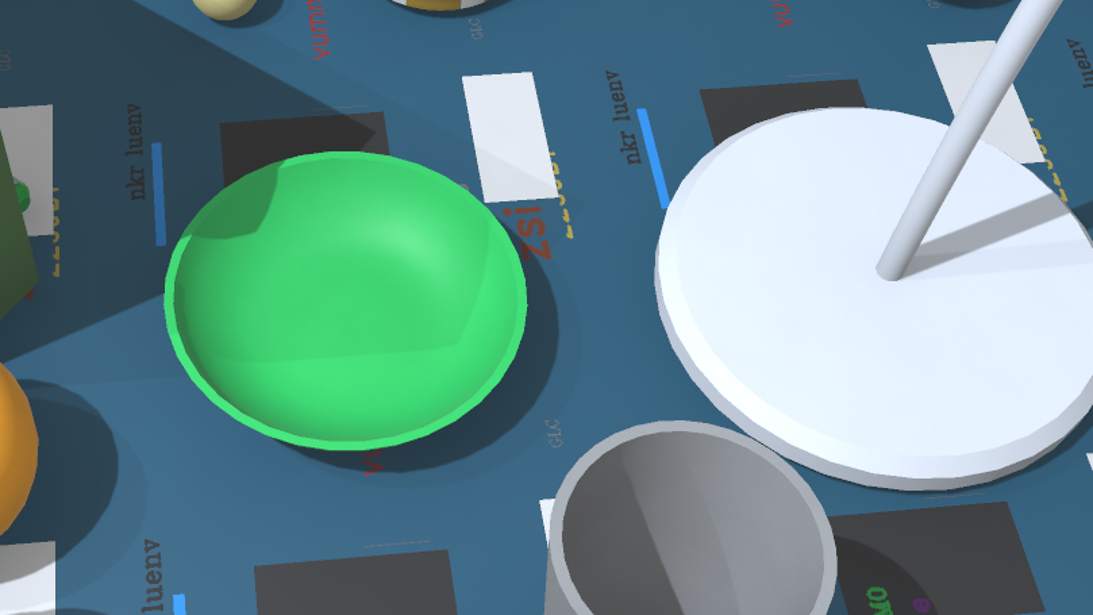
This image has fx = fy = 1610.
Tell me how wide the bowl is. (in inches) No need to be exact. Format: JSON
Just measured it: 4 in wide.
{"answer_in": 4}
